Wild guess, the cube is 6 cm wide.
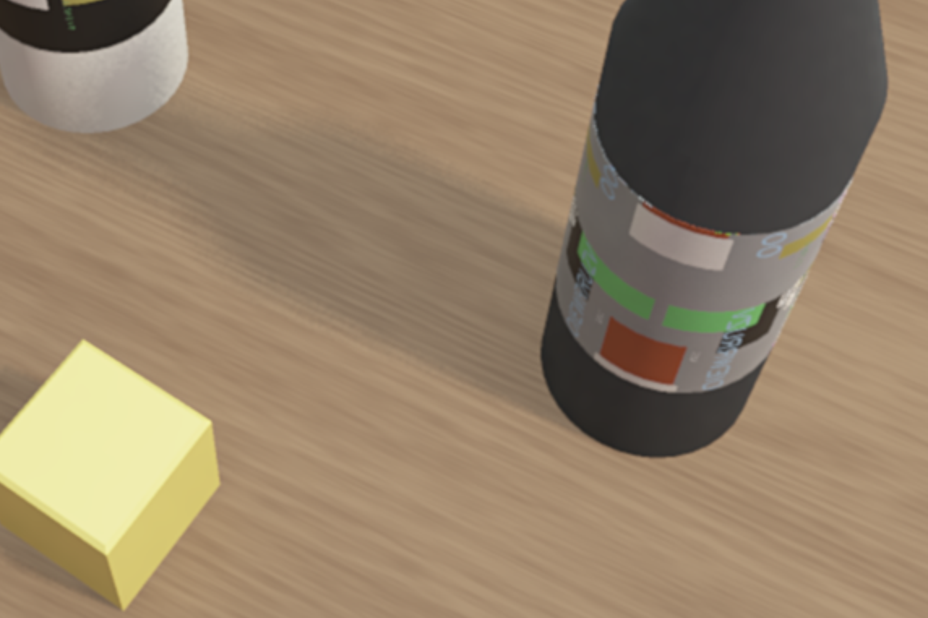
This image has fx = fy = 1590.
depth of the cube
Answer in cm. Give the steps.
Physical span ≈ 5.3 cm
Edge pixels: (22, 410), (182, 531)
Apparent span = sqrt((182 - 22)^2 + (531 - 410)^2) = 201 px
Depth = focal length * physical span / apparent span = 1590 * 5.3 / 201 = 41.9 cm
